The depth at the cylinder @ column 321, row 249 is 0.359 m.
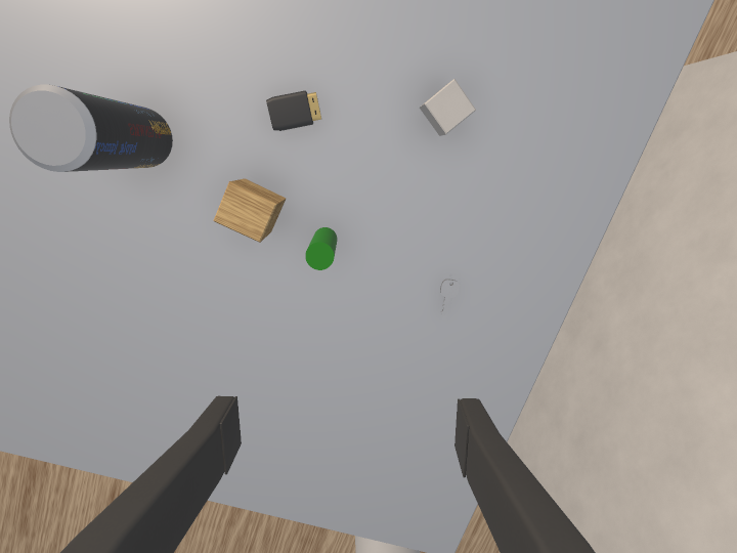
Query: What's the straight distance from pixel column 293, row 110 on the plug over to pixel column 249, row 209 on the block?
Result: ~0.101 m.
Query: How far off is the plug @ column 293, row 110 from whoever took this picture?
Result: ~0.393 m.
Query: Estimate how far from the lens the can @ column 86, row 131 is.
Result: ~0.278 m.
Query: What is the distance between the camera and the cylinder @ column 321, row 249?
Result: 0.359 m.
